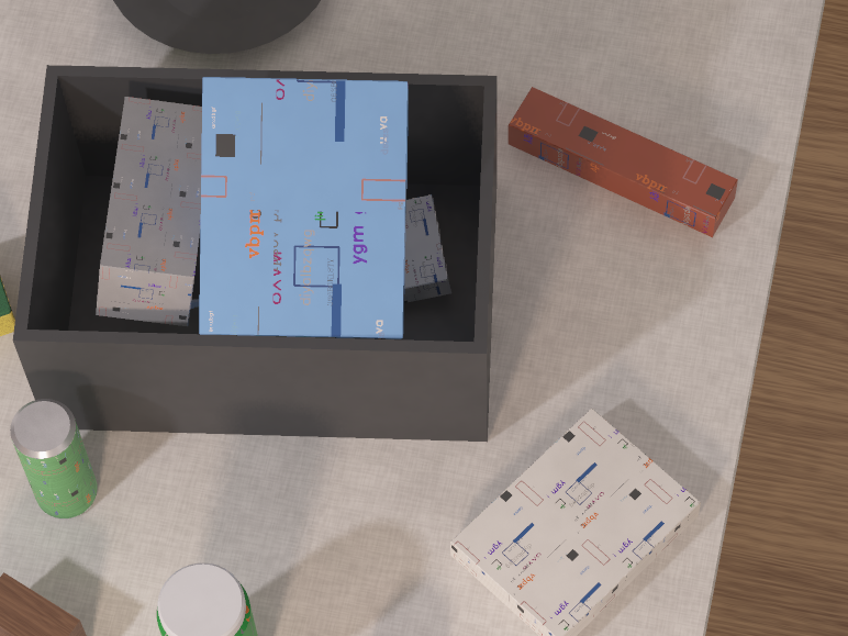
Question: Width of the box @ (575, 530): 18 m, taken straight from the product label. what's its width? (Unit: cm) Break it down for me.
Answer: 18 m can't be right, so I'll go by the picture.
Distance ≈ 216.8 cm
Edge pixels: (501, 601), (647, 456)
Size in the image = √((647 - 501)² + (601 - 456)²) = 206 px
Focal length ≈ 2620 px
Real size = distance · size in the image / focal length = 216.8 · 206 / 2620 = 17.0 cm
